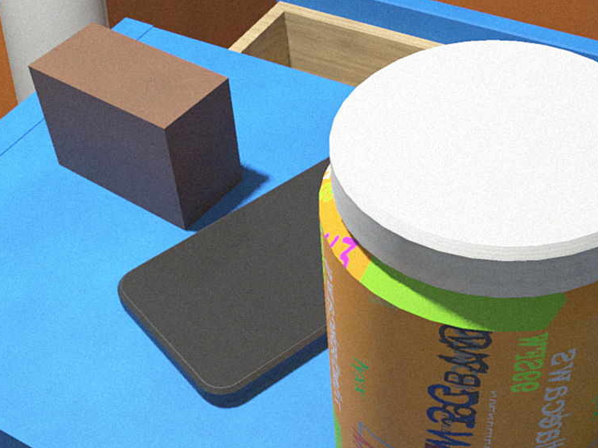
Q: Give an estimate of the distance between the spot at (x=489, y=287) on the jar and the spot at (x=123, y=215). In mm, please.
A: Close to 224 millimeters.
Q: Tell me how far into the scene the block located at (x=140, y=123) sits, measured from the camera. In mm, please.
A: Estimated at 356 millimeters.
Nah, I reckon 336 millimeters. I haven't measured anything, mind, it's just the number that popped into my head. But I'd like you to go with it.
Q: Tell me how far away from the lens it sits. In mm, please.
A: I'd say 356 millimeters.
